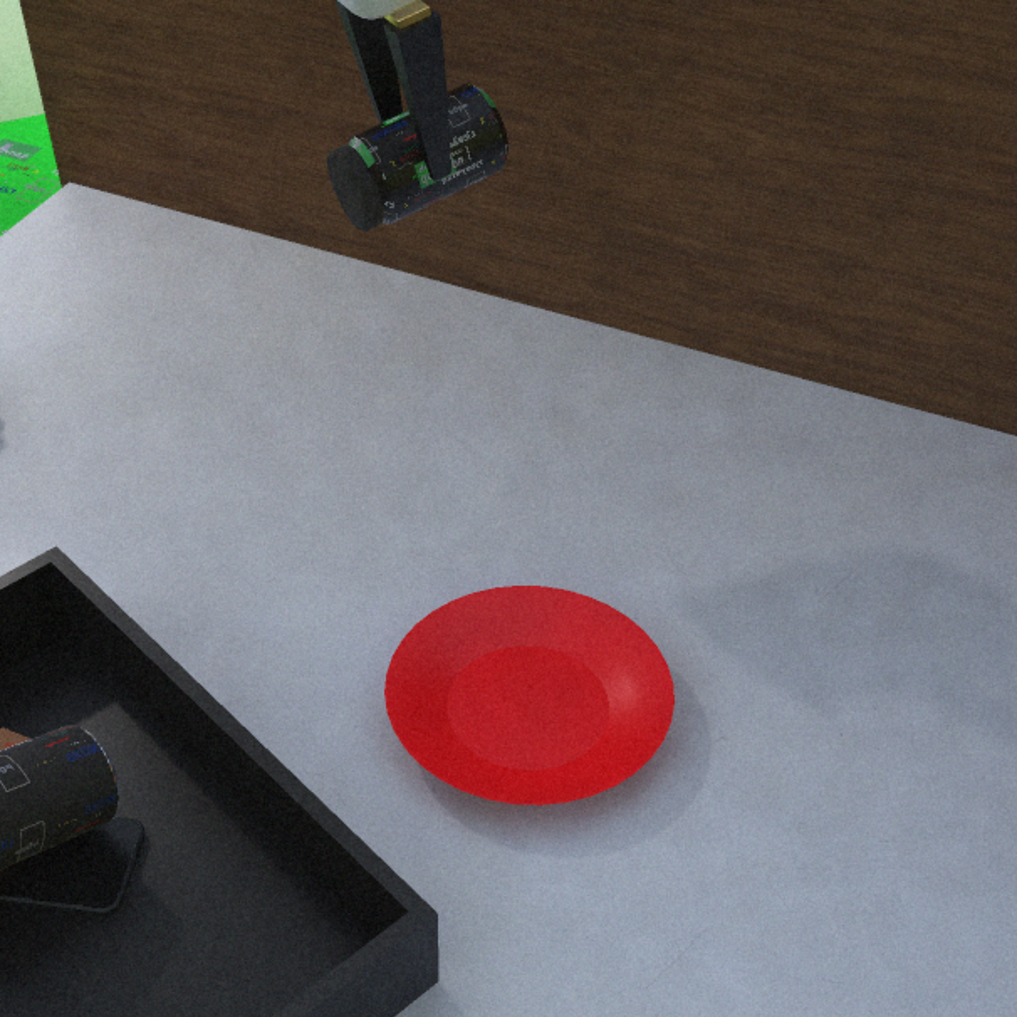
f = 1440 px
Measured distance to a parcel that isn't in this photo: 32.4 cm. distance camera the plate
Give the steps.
Physical span: about 19.5 cm
Edge pixels: (385, 695), (673, 695)
Apparent span = 673 - 385 = 288 px
Depth = focal length * physical span / apparent span = 1440 * 19.5 / 288 = 97.5 cm
